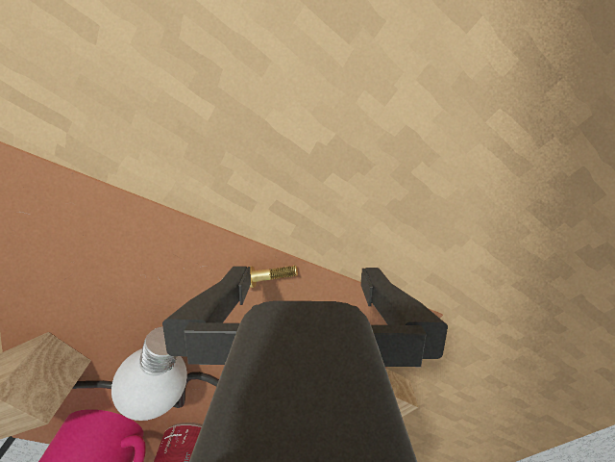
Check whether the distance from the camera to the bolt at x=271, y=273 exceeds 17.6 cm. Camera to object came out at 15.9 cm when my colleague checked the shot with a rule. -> No.
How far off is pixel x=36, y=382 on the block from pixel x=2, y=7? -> Around 19.8 cm.
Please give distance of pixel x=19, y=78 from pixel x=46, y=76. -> Around 1.1 cm.
